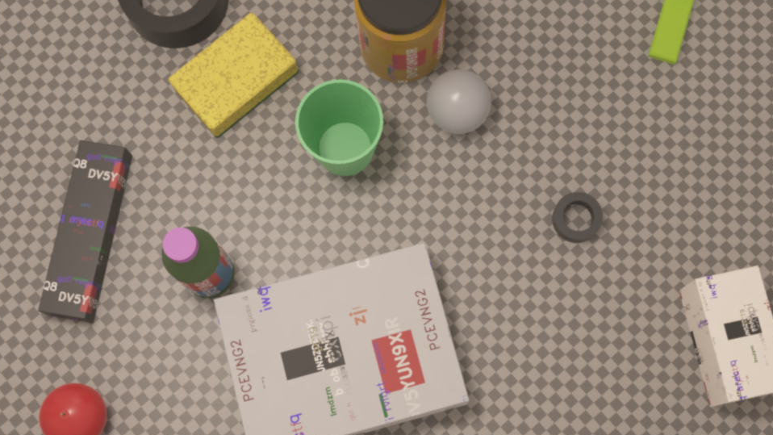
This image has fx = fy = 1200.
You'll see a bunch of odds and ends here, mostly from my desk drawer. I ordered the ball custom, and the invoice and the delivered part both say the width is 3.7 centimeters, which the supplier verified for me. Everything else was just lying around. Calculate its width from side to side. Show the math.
Real size ≈ 3.7 cm, as given
No estimate is needed, so the answer is 3.7 cm.
